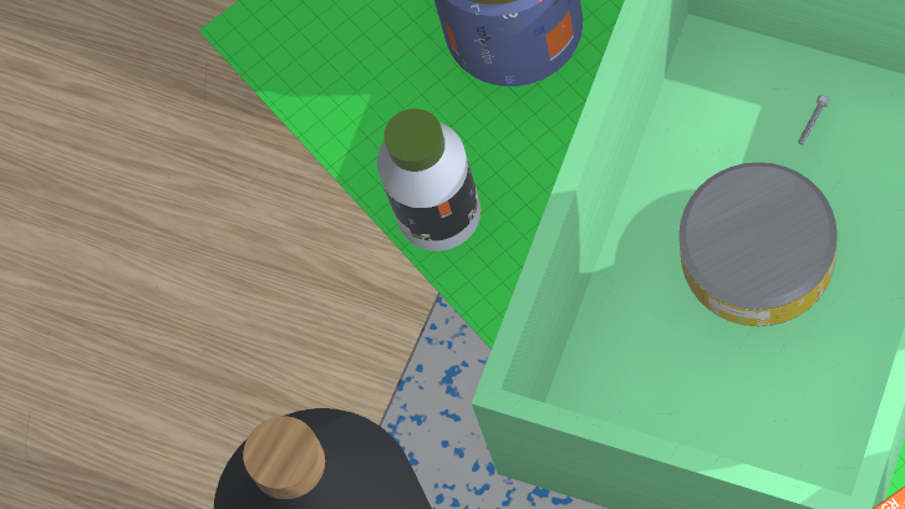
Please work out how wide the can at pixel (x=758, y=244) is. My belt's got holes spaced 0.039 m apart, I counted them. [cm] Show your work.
Depth ~ 129.1 cm
Edges: (680, 243), (835, 243)
Size in pixels = 835 - 680 = 155 px
Focal length ~ 2420 px
Physical size = depth * size in pixels / focal length = 129.1 * 155 / 2420 = 8.3 cm
